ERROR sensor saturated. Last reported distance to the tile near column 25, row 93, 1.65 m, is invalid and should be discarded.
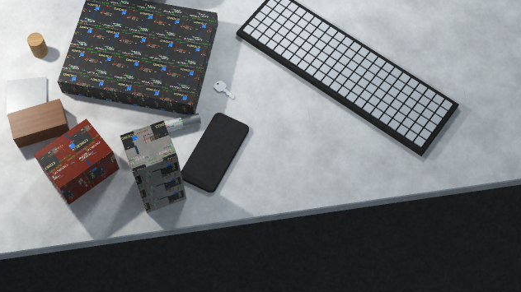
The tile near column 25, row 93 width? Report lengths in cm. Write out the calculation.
Depth ≈ 166.5 cm
Endpoints: (6, 98), (46, 94)
Apparent size = √((46 - 6)² + (98 - 94)²) = 40 px
Focal length ≈ 880 px
Physical size = depth × apparent size / focal length = 166.5 × 40 / 880 = 7.6 cm
